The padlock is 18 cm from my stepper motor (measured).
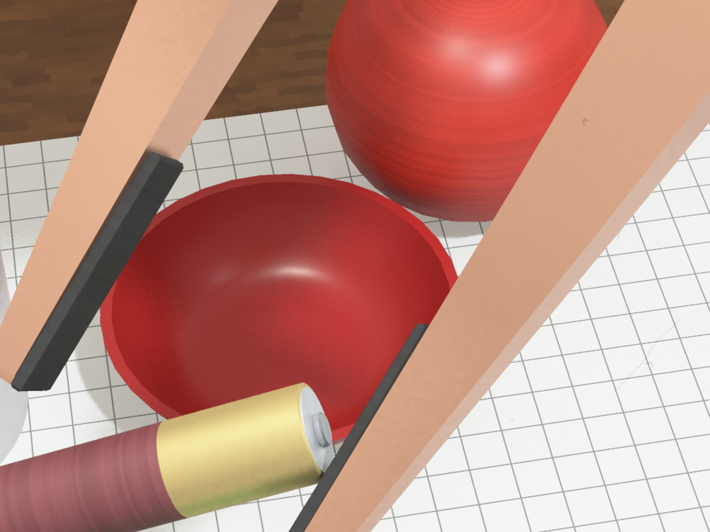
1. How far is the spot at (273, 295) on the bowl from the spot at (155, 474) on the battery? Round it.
27 cm
